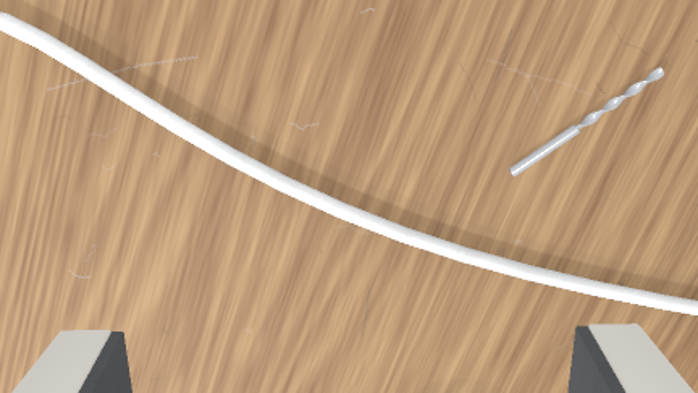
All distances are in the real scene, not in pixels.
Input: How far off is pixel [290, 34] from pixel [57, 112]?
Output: about 7.5 cm
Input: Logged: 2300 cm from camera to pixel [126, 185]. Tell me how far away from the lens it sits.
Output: I think there's been a mix-up: it looks like 22.2 cm, not 2300 cm.
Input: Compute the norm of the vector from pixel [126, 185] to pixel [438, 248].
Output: about 10.3 cm
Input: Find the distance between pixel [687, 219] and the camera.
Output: about 23.5 cm
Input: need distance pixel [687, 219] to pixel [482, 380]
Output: about 9.2 cm
